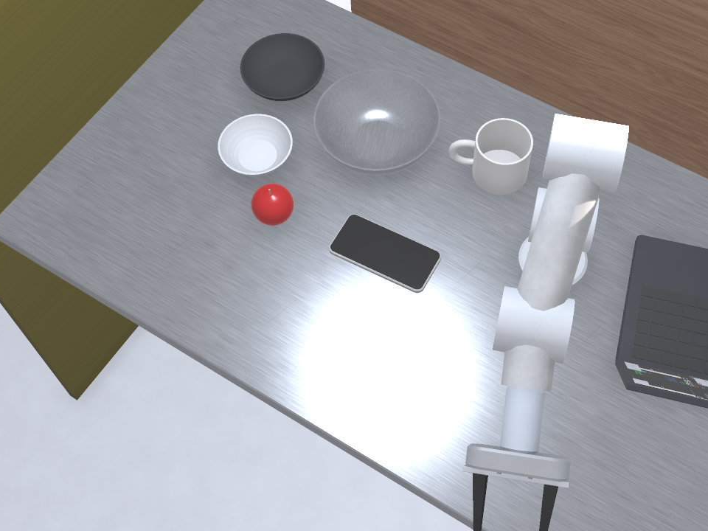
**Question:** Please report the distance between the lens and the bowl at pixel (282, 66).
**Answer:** 1.611 m

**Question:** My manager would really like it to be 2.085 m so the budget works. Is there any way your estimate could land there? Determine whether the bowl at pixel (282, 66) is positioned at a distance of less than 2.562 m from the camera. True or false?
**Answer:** True

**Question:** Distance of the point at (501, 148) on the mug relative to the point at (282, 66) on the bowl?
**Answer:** 0.374 m

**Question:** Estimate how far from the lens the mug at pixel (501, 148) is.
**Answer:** 1.514 m

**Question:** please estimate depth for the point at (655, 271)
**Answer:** 1.395 m

